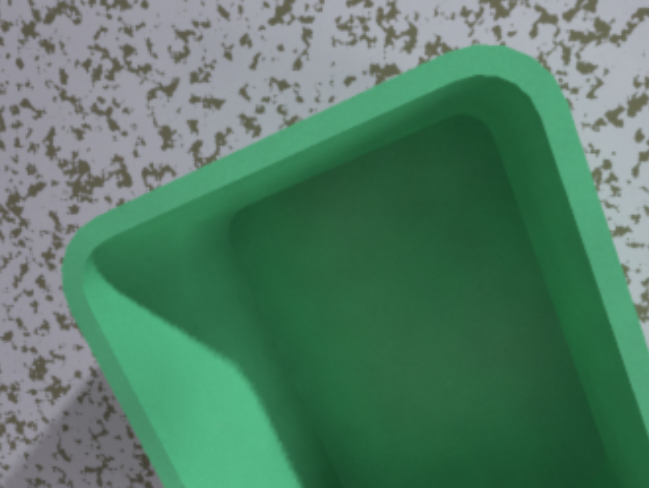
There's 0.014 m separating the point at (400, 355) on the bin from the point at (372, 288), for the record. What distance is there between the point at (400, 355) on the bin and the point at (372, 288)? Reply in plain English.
It comes to 0.014 m.

